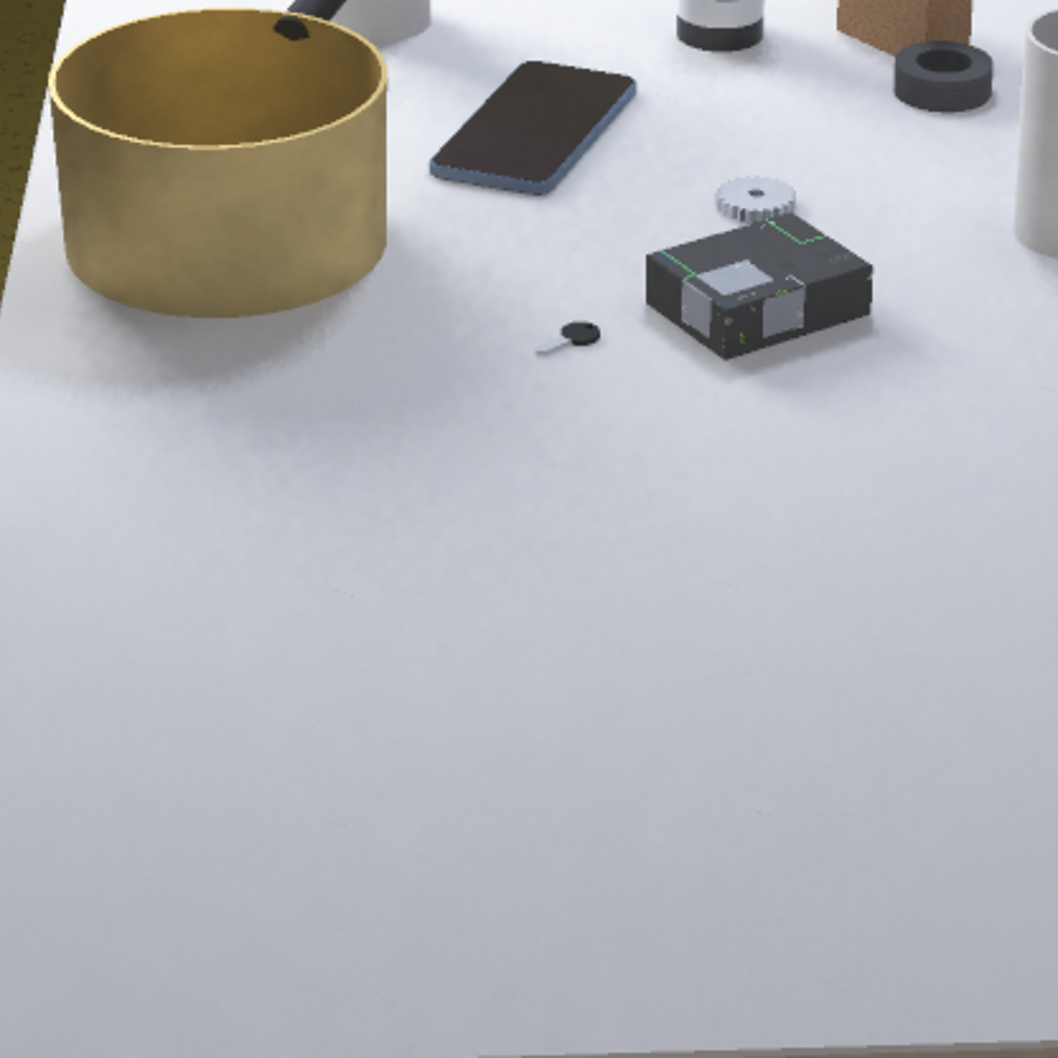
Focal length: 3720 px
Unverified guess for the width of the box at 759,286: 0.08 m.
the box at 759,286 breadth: 0.1 m.
